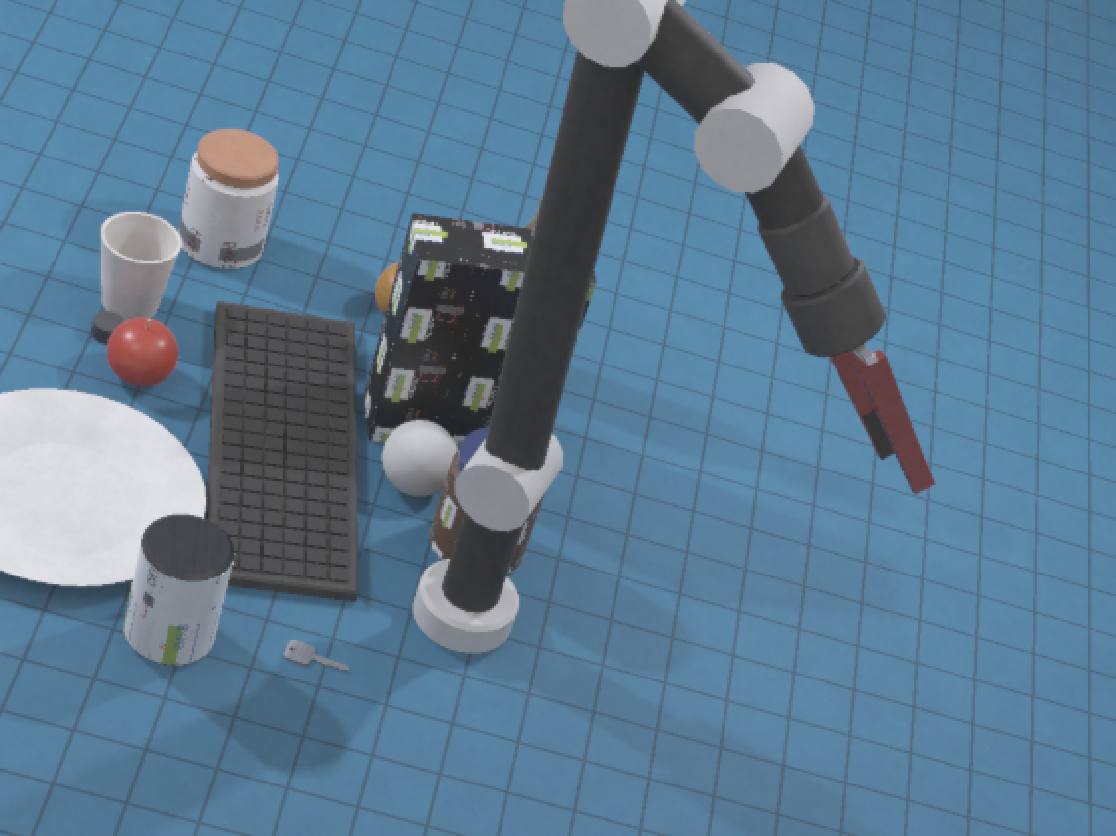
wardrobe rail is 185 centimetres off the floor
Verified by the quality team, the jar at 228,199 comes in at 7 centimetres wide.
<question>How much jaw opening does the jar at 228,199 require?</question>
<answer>7 centimetres.</answer>
